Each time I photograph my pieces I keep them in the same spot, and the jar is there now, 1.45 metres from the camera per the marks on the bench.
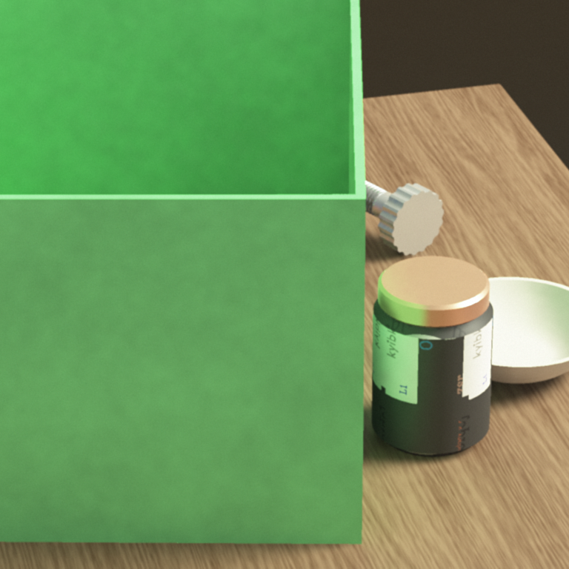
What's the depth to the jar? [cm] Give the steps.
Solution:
Distance ≈ 145.0 cm (given)
Answer: 145.0 cm
